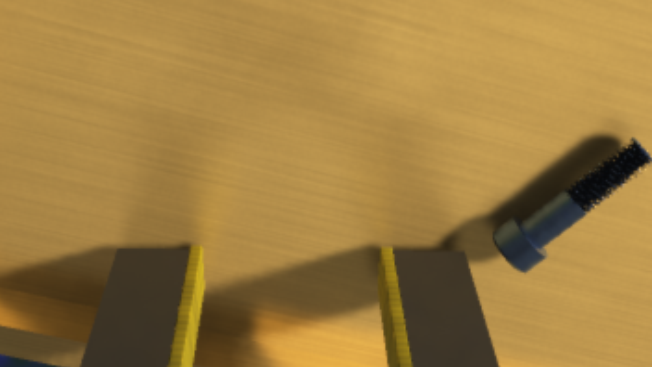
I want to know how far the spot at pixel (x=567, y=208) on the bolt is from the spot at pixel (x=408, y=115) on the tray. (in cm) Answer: 3.2 cm
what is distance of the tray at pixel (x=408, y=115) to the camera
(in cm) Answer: 14.5 cm
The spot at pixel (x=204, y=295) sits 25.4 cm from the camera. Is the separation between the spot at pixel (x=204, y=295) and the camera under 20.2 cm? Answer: no
